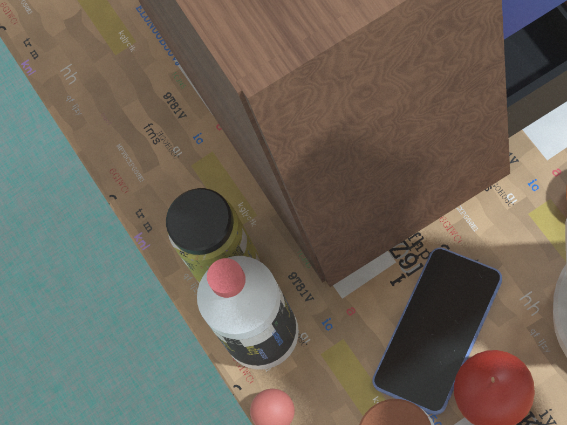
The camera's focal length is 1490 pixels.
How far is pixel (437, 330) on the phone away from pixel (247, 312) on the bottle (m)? Between pixel (437, 330) on the phone and pixel (247, 312) on the bottle, the distance is 0.2 m.
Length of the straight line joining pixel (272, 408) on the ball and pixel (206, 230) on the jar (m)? The Euclidean distance from pixel (272, 408) on the ball to pixel (206, 230) on the jar measures 0.17 m.
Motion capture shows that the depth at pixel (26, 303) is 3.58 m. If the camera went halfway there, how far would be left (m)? That would be 1.79 m.
